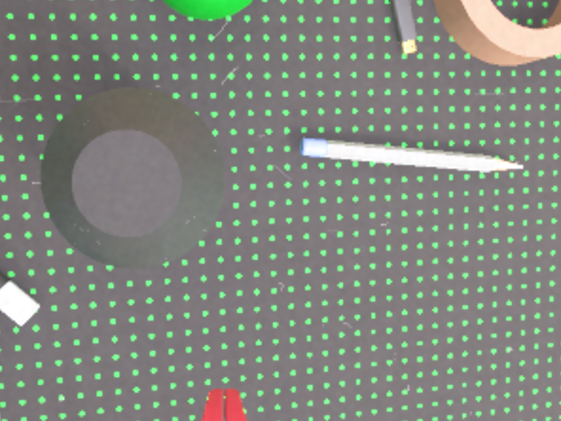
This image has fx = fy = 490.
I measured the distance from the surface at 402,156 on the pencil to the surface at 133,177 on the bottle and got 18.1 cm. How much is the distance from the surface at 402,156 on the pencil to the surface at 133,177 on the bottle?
18.1 cm

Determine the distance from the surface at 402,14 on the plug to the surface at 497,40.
4.9 cm

